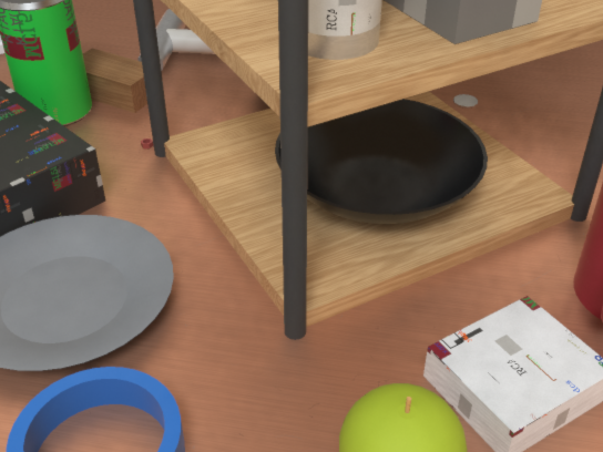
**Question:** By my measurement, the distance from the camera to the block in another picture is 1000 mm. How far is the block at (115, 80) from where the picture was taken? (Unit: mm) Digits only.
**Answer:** 722

